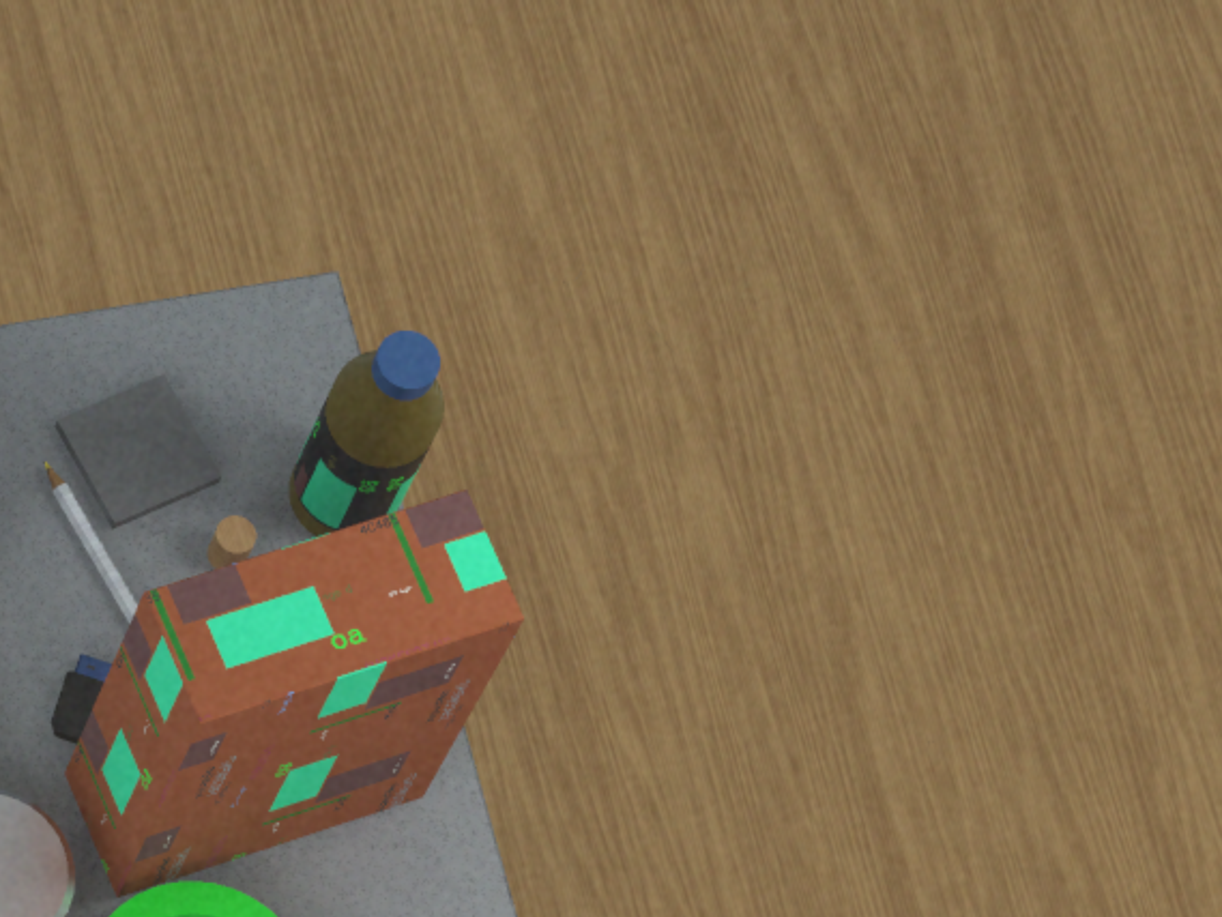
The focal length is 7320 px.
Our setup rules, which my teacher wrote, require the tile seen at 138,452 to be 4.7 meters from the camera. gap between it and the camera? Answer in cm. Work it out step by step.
Actual size ~ 6.0 cm
Edge pixels: (84, 478), (191, 424)
Size in pixels = sqrt((191 - 84)**2 + (478 - 424)**2) = 120 px
Depth = focal length * actual size / size in pixels = 7320 * 6.0 / 120 = 366.0 cm
